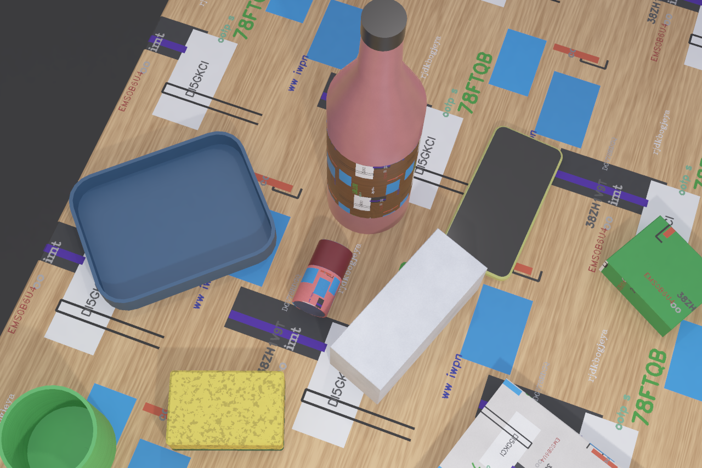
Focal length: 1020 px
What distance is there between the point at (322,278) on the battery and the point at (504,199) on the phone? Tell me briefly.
It comes to 7.4 inches.
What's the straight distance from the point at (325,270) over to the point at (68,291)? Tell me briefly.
They're about 9.1 inches apart.
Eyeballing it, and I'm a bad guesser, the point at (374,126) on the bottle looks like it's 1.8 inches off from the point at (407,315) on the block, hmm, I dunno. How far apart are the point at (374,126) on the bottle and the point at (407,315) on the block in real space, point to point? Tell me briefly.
Roughly 7 inches.
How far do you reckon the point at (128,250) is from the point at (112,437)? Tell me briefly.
Just about 6.7 inches.
